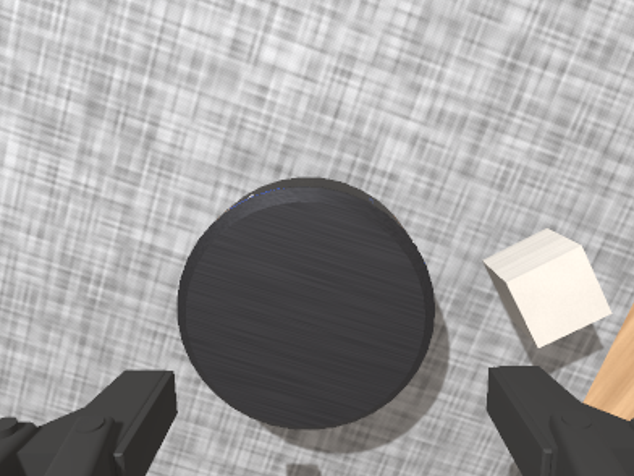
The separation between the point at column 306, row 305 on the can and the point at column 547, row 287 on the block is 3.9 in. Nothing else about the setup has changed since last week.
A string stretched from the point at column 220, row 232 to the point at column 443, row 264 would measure 4.3 in.
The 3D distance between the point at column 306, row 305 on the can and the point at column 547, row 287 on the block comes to 3.9 in.
